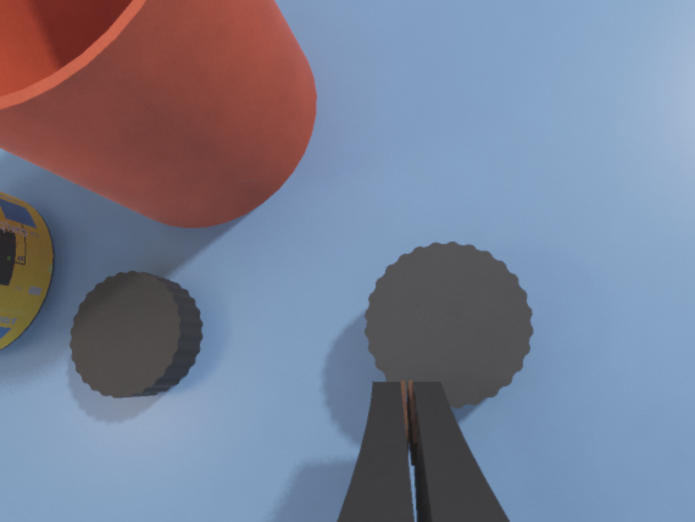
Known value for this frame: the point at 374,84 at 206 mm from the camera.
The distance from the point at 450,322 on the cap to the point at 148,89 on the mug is 104 mm.
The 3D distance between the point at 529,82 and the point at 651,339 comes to 100 mm.
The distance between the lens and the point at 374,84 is 206 mm.
